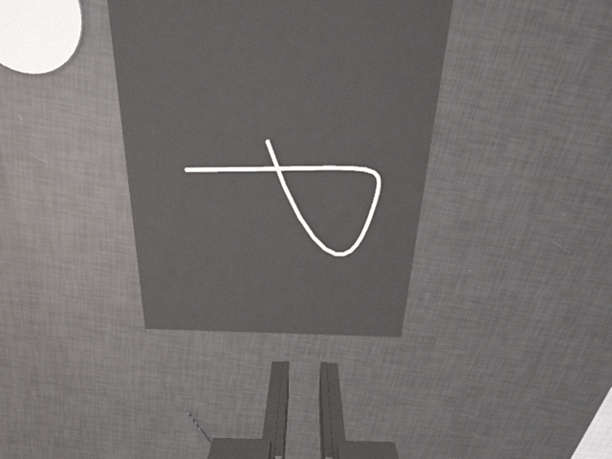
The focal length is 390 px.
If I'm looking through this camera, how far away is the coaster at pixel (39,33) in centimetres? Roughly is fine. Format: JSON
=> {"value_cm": 34}
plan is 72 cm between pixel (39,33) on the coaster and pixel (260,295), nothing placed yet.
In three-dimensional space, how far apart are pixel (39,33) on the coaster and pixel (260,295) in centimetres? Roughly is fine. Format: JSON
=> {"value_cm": 32}
